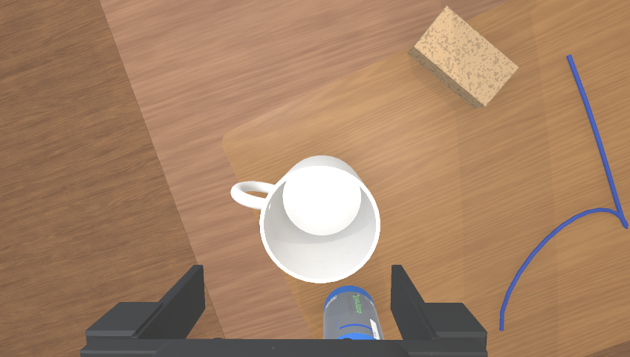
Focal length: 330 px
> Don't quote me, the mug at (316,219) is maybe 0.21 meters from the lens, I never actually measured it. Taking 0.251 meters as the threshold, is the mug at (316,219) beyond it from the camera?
yes
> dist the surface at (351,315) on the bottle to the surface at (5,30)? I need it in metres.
1.598 meters
